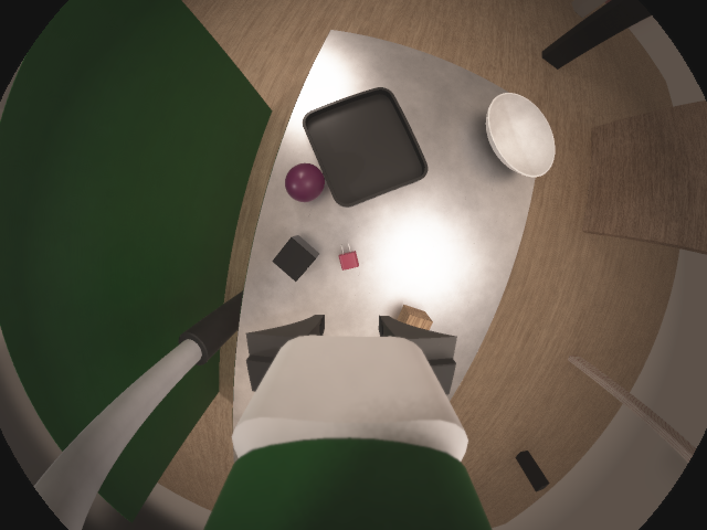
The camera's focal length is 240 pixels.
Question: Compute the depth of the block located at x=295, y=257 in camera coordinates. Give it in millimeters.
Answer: The depth is 385 millimeters.

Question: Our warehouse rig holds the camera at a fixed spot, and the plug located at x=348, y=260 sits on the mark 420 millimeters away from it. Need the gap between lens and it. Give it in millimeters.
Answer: That's 420 millimeters.

